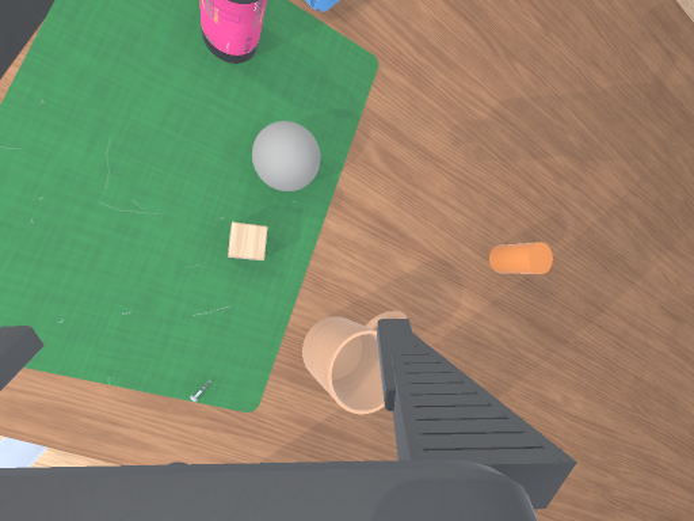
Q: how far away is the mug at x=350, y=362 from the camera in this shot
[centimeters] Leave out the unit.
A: 39.4
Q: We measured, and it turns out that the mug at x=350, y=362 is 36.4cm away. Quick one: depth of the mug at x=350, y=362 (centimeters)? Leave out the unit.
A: 36.4
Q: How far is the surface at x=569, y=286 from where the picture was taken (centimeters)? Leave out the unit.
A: 49.1
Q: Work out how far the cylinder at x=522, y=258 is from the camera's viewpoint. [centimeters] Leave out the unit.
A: 39.2
